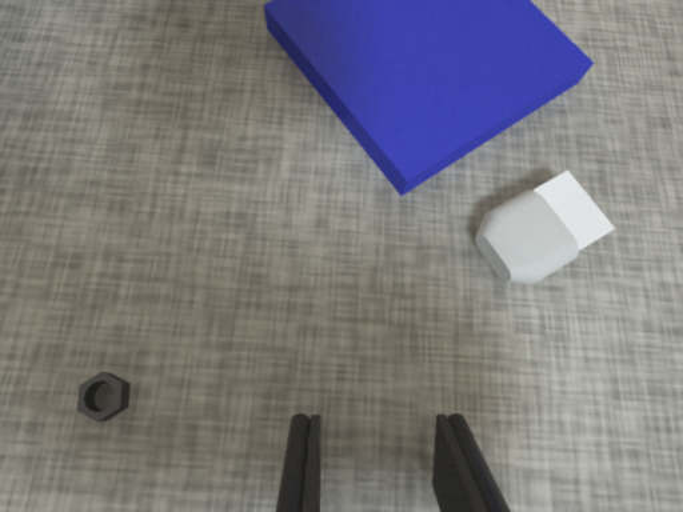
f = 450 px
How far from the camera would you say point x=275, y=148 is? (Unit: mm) The camera sees point x=275, y=148 at a depth of 132 mm.
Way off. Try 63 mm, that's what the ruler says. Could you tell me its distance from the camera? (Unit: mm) The camera is separated from point x=275, y=148 by 63 mm.
